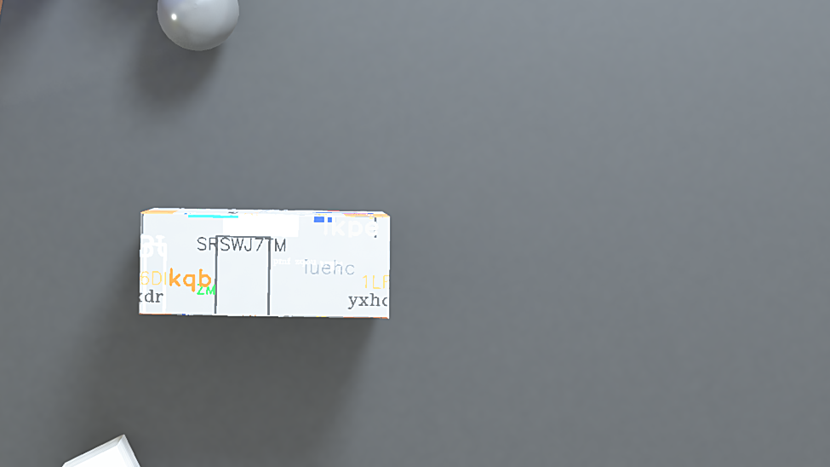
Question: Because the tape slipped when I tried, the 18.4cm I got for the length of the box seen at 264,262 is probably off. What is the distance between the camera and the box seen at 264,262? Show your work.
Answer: Real span ≈ 16.4 cm
Edge pixels: (140, 260), (388, 265)
Span in the image = sqrt((388 - 140)^2 + (265 - 260)^2) = 248 px
Focal length ≈ 1540 px
Distance from the camera = focal length * real span / span in the image = 1540 * 16.4 / 248 = 101.8 cm
